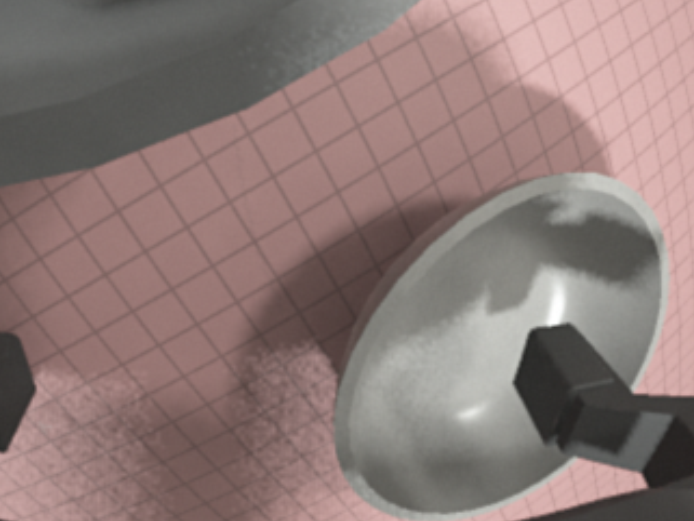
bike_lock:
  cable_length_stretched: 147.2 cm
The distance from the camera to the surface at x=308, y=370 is 12.1 cm.
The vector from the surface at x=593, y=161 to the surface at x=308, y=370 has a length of 8.9 cm.
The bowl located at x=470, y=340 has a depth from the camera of 12.8 cm.
